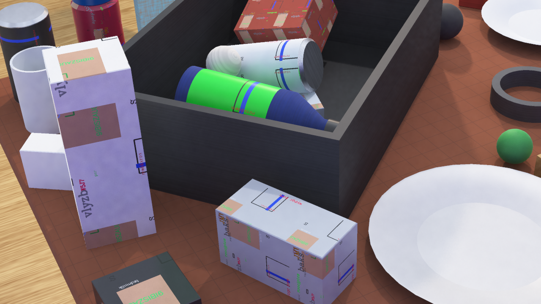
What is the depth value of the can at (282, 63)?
Approx. 102.5 cm
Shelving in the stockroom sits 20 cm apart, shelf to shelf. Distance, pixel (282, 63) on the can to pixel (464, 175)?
Approx. 25.1 cm
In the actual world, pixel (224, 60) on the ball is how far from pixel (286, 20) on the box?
Approx. 11.7 cm
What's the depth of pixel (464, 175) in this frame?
Approx. 93.9 cm
